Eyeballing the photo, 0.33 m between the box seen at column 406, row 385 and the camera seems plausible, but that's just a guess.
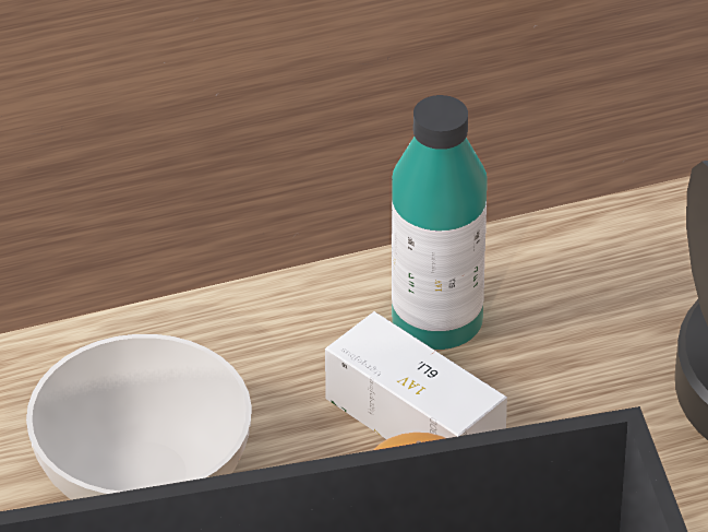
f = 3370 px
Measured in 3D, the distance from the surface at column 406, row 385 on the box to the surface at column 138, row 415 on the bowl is 0.15 m.
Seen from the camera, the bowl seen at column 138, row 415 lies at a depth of 1.88 m.
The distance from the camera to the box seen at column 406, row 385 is 1.86 m.
